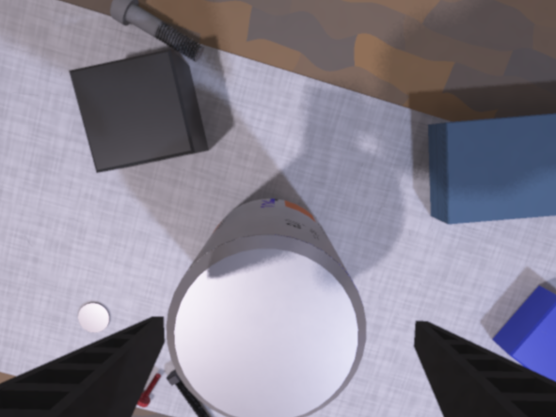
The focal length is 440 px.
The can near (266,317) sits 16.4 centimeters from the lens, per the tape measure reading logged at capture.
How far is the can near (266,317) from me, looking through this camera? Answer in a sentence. Relative to the camera, the can near (266,317) sits at a depth of 16.4 centimeters.
